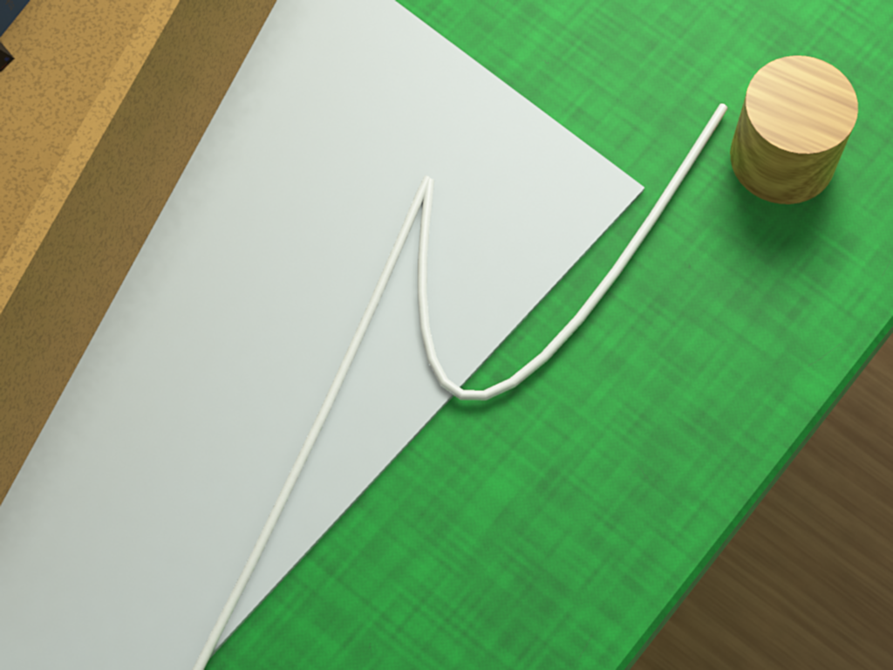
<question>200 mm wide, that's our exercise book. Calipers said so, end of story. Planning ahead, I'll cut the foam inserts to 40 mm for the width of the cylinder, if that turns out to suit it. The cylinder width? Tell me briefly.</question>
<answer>35 mm or so.</answer>
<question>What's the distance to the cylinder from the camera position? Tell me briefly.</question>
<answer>The cylinder sits about 573 mm away.</answer>
